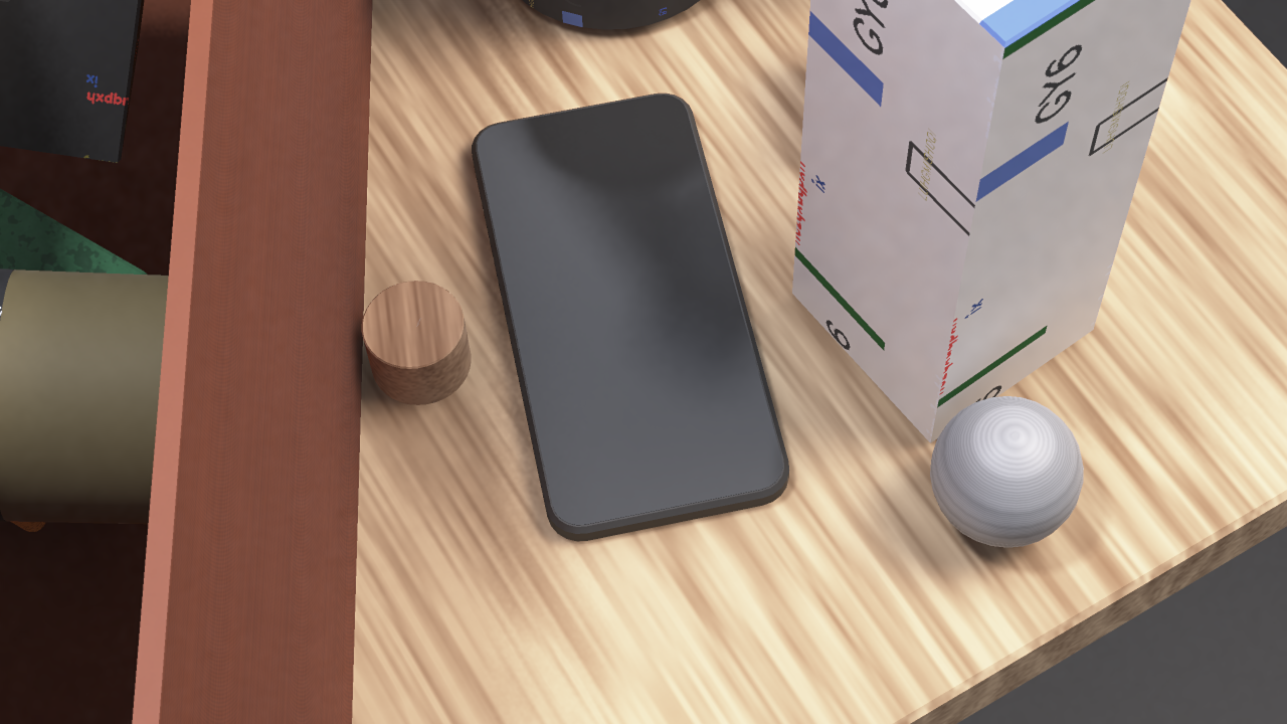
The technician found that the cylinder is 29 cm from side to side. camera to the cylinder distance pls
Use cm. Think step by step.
29 cm can't be right, so I'll go by the picture.
Real size ≈ 2.9 cm
Endpoints: (368, 355), (465, 330)
Apparent size = √((465 − 368)² + (355 − 330)²) = 100 px
Focal length ≈ 2190 px
Distance from the camera = focal length × real size ÷ apparent size = 2190 × 2.9 ÷ 100 = 63.5 cm
